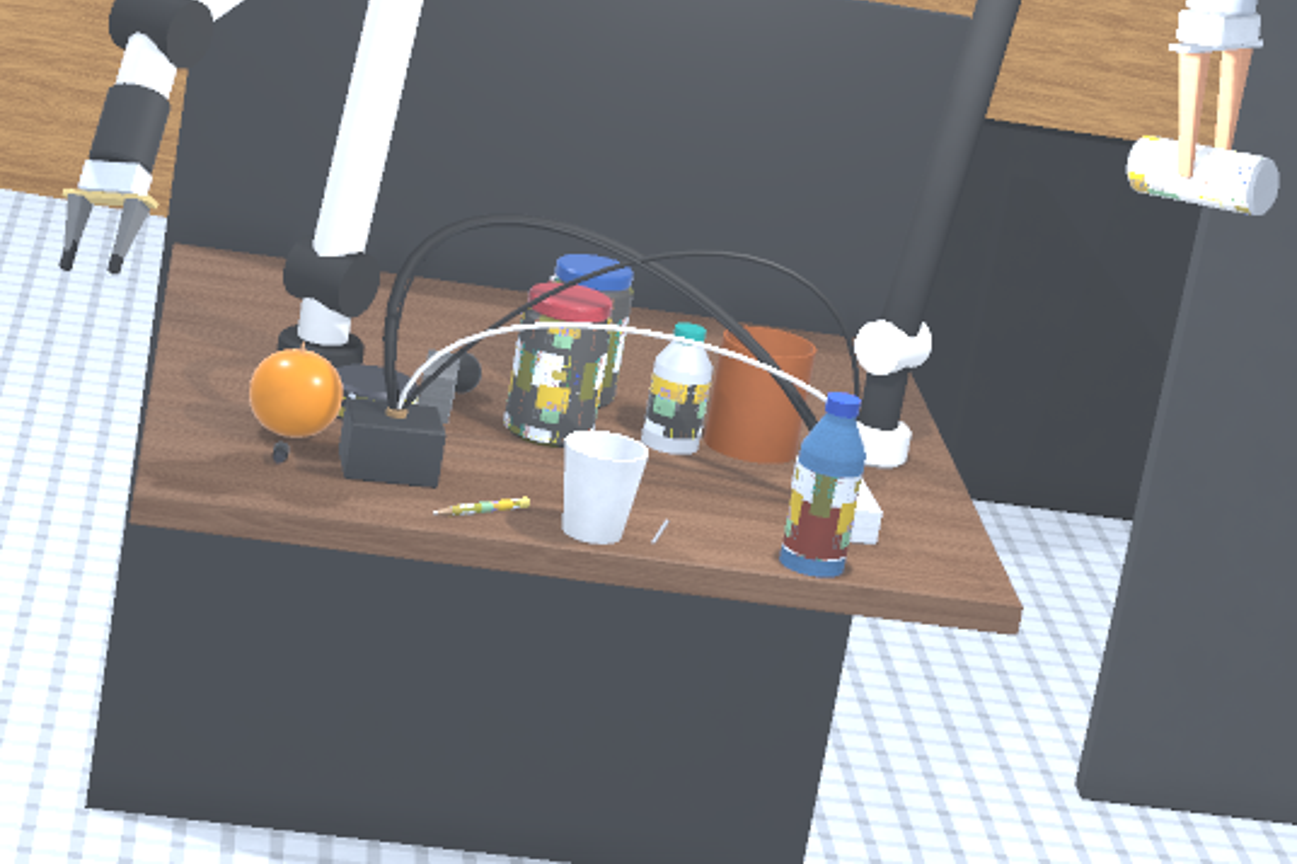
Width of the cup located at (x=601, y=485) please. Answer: 0.2 feet.
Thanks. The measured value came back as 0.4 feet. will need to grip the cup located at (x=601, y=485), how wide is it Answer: 0.4 feet.
